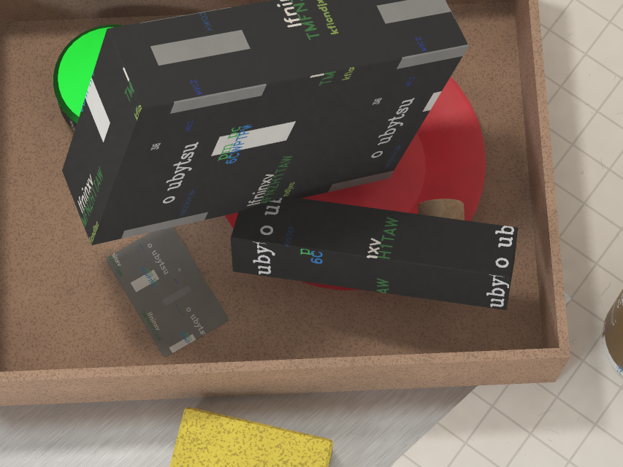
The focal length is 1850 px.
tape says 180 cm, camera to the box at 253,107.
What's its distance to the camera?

180 cm

